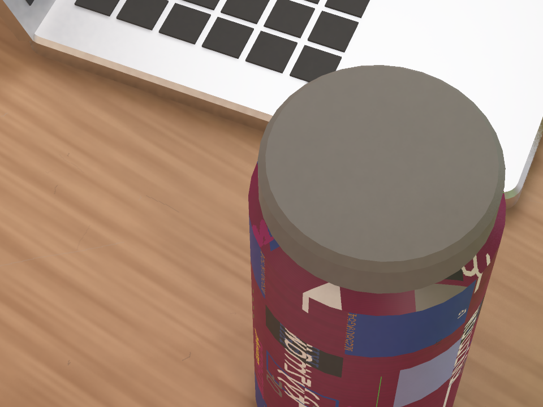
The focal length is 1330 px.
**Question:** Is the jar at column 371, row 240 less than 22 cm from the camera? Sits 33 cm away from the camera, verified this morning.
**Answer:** no

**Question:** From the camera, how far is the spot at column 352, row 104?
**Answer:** around 35.1 cm

